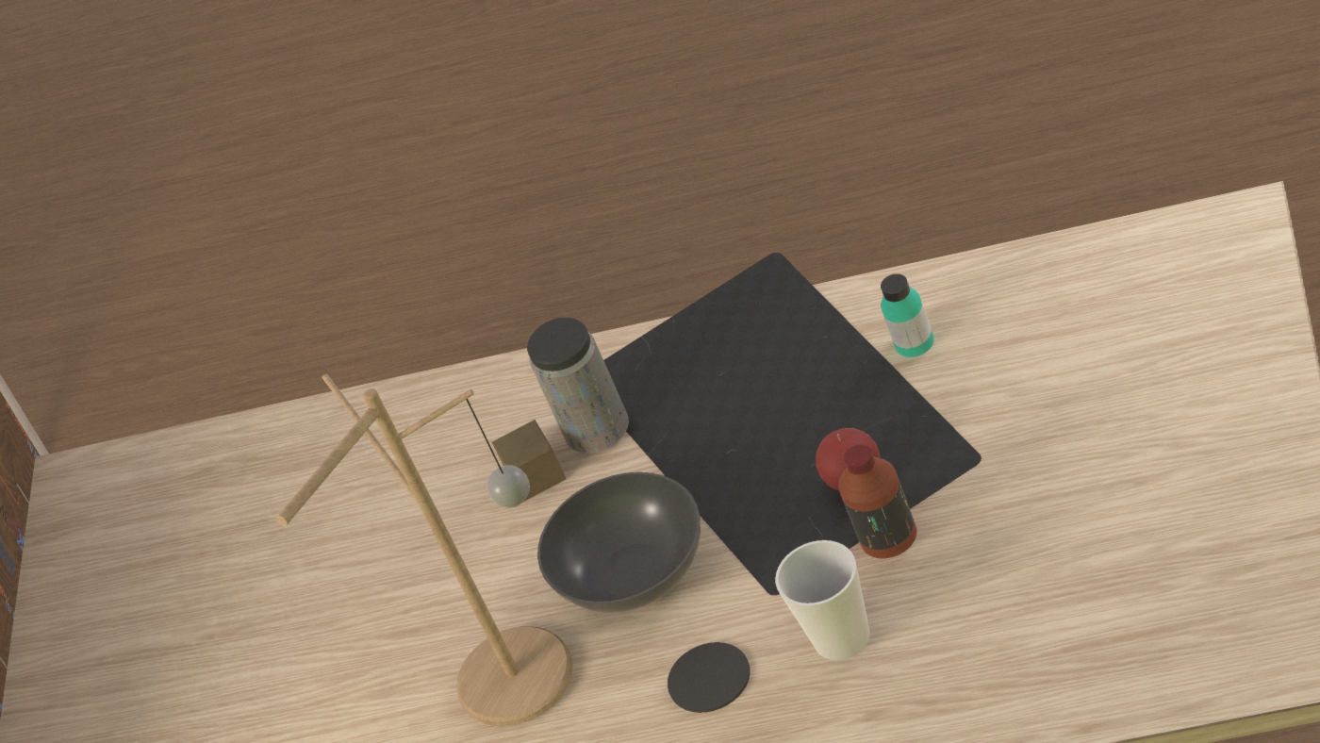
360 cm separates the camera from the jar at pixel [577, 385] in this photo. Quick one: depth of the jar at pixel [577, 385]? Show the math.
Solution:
Distance from the camera ≈ 360.0 cm (given)
Answer: 360.0 cm
